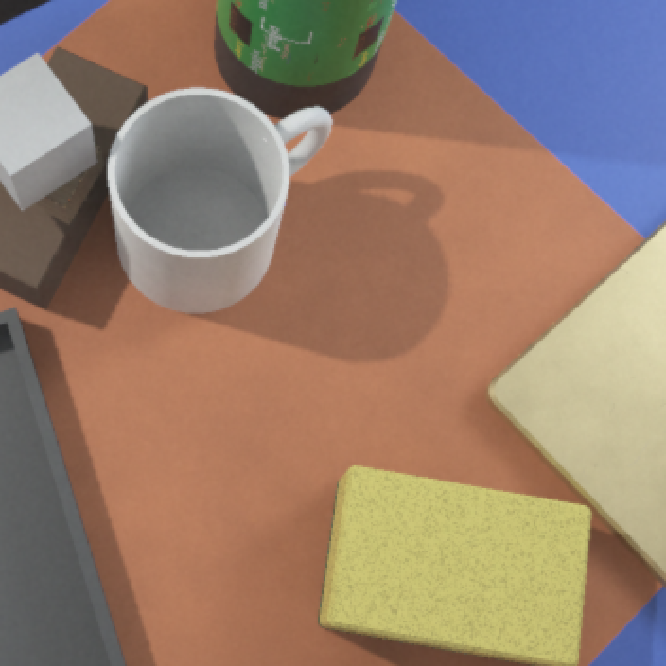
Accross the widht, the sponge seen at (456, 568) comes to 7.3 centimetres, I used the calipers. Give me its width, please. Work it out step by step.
Real size = 7.3 cm, as given
There's nothing to calculate: the width is 7.3 cm.
